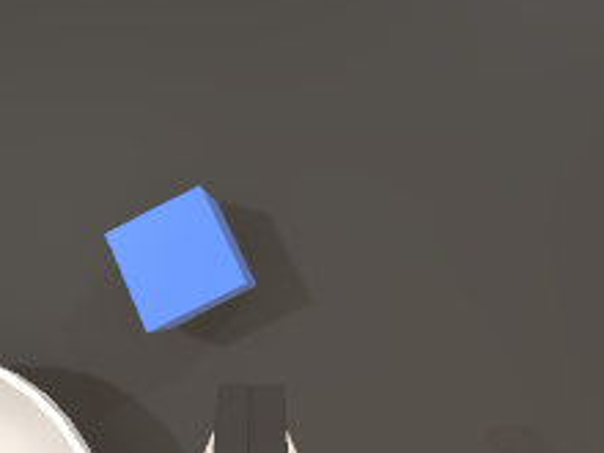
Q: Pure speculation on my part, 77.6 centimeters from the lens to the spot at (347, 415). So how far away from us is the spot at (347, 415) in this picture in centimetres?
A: 31.6 centimeters
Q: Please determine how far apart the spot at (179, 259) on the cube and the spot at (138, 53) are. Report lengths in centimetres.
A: 12.9 centimeters
